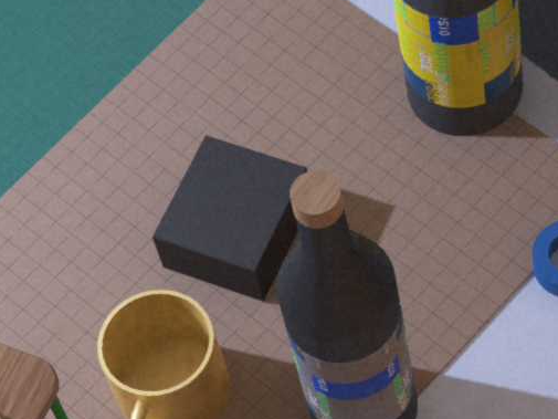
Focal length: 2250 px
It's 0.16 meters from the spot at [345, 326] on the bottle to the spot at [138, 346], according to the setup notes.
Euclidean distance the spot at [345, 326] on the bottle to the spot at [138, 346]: 0.16 meters
